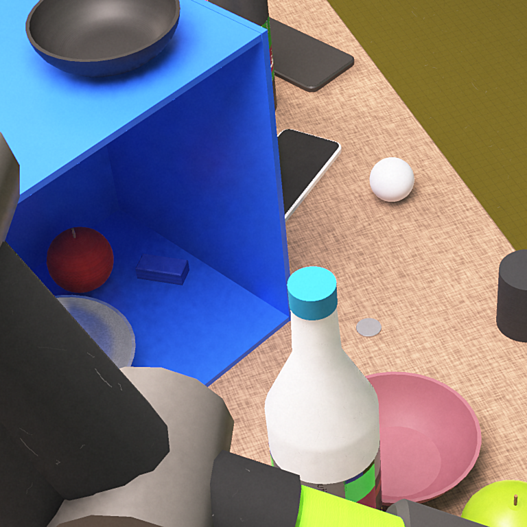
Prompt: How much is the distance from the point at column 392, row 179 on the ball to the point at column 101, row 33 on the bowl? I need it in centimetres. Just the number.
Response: 38.3

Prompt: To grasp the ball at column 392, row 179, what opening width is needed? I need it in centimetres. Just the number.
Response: 4.1

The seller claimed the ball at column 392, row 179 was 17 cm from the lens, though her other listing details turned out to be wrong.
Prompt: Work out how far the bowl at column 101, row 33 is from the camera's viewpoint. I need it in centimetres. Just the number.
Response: 103.3

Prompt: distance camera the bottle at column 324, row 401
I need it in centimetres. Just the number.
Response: 87.1

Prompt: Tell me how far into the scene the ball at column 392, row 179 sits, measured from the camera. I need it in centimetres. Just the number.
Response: 129.5

